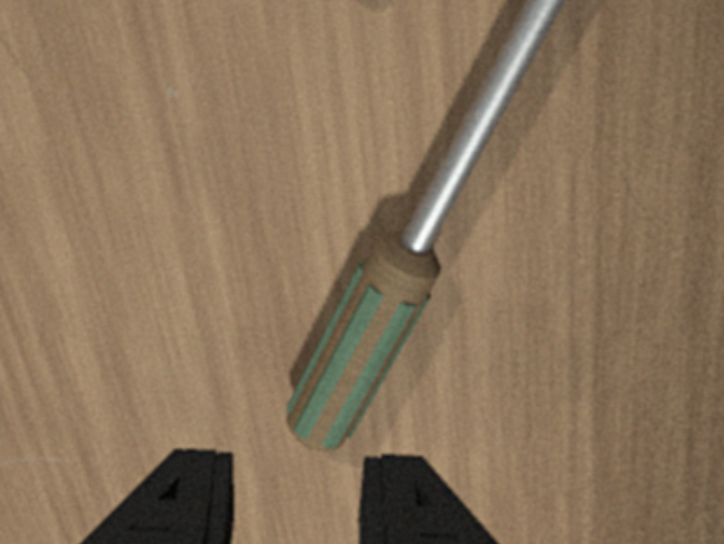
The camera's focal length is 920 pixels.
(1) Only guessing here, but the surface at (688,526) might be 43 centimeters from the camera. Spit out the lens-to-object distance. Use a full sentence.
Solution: The surface at (688,526) sits 25.8 centimeters from the camera.
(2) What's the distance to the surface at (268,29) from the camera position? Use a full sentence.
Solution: The depth of the surface at (268,29) is 17.9 centimeters.
